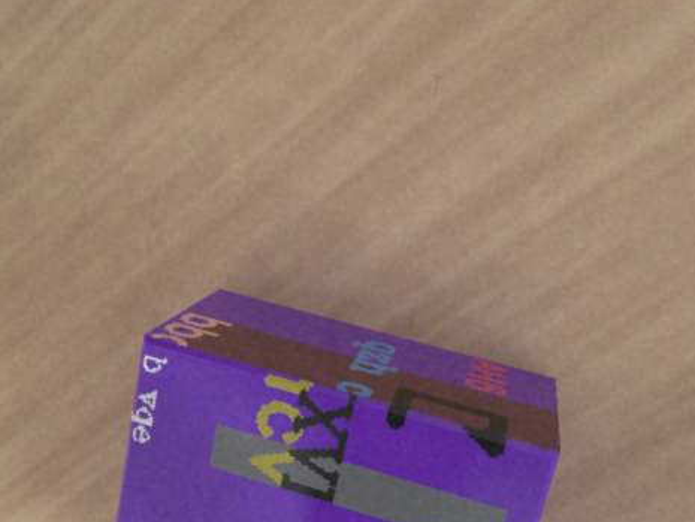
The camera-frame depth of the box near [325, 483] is 12 centimetres.
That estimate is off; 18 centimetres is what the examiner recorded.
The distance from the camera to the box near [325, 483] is 18 centimetres.
